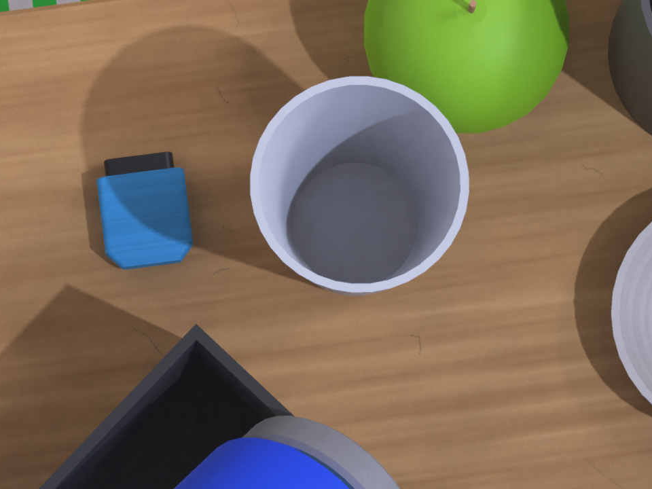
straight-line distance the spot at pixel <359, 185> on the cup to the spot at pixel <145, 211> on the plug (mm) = 81
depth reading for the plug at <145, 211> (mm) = 1148
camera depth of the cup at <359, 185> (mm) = 1158
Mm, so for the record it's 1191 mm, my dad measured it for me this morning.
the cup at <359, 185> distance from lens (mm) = 1191
